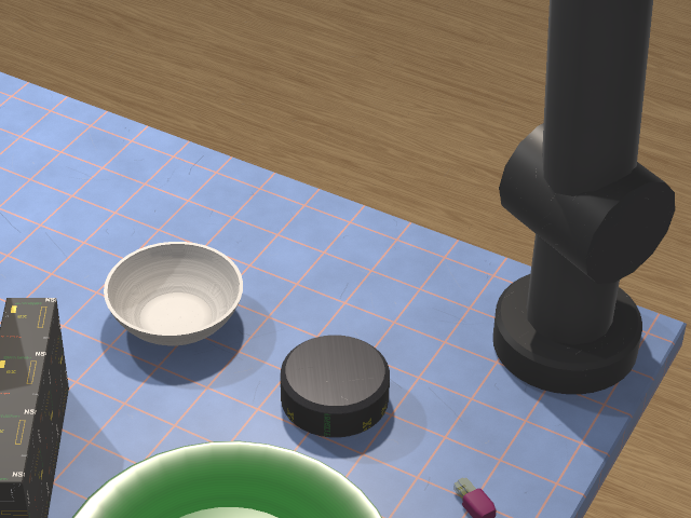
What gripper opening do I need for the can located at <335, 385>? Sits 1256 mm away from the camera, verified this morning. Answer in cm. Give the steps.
Depth = 125.6 cm, as given
Edges: (281, 385), (389, 385)
Apparent size = 389 - 281 = 108 px
Focal length ≈ 1640 px
Real size = depth * apparent size / focal length = 125.6 * 108 / 1640 = 8.3 cm
